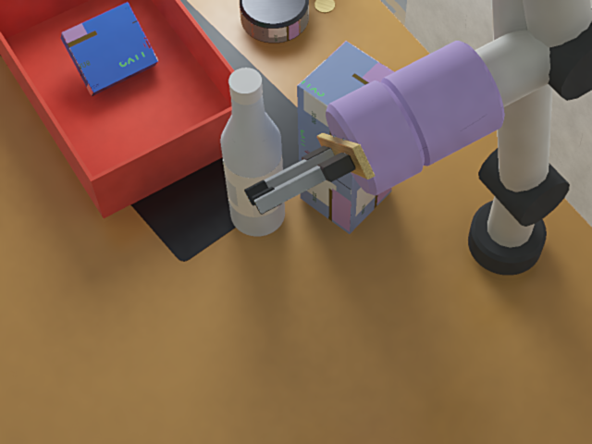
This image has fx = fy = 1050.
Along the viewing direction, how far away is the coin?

1313 millimeters.

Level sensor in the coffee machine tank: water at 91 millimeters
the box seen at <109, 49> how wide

89 millimeters.

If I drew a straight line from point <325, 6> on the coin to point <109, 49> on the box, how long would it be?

277 millimeters.

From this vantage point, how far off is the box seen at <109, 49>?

1226 millimeters.

